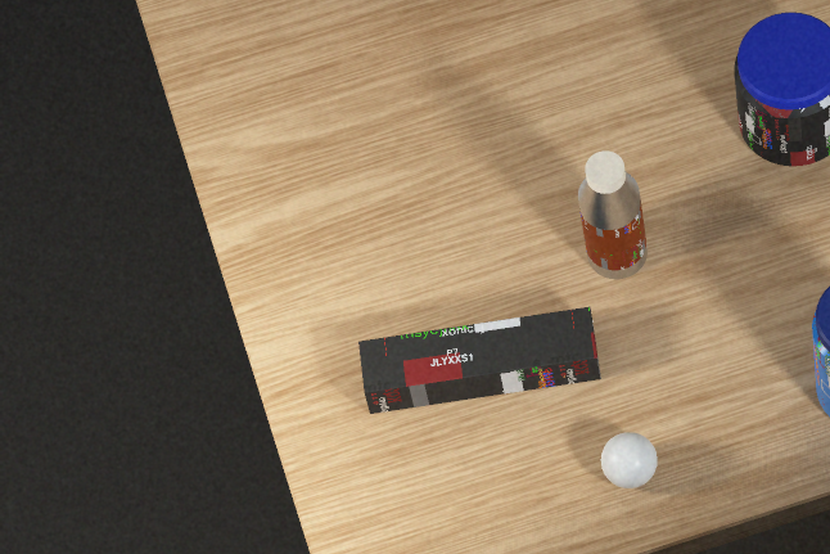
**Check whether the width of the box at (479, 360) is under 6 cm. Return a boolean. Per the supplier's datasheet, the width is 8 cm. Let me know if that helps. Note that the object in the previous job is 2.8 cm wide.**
False.

